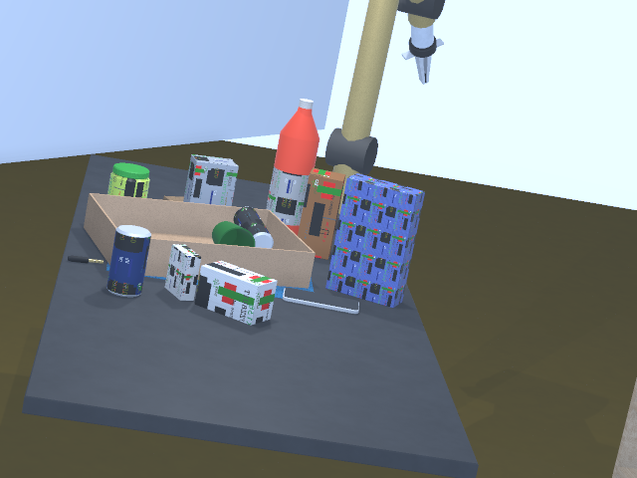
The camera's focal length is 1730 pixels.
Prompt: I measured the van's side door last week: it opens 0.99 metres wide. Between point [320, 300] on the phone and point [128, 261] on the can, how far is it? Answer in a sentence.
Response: The direct distance between point [128, 261] on the can and point [320, 300] on the phone works out to 0.42 metres.

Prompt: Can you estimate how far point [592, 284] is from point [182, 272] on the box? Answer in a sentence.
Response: The segment joining point [182, 272] on the box and point [592, 284] has a length of 3.77 metres.

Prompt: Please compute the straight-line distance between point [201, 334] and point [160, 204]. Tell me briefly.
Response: Straight-line distance, point [201, 334] to point [160, 204]: 0.62 metres.

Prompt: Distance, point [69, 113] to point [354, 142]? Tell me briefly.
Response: Point [69, 113] and point [354, 142] are 3.37 metres apart.

